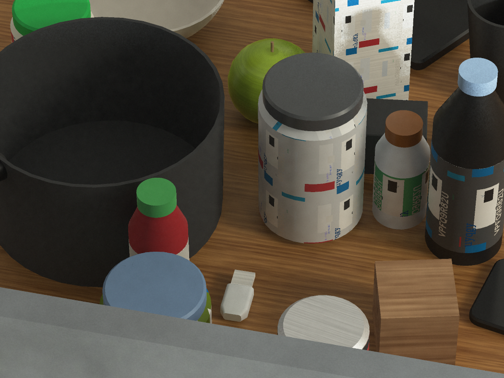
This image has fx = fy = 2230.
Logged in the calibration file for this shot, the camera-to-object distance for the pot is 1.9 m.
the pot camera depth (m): 1.9
